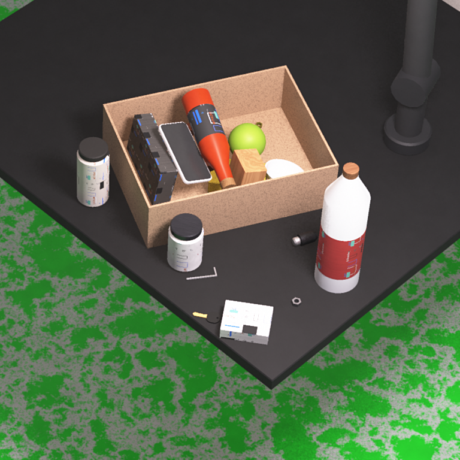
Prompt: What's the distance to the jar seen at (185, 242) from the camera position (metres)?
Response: Maybe 4.3 metres.

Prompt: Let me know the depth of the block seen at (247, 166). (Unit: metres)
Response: It's 4.42 metres away.

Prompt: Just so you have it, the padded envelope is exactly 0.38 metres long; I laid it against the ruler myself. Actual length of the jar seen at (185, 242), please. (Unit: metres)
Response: I'd say 0.12 metres.

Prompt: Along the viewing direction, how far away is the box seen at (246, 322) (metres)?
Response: Somewhere near 4.25 metres.

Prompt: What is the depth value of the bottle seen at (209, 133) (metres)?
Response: Somewhere near 4.44 metres.

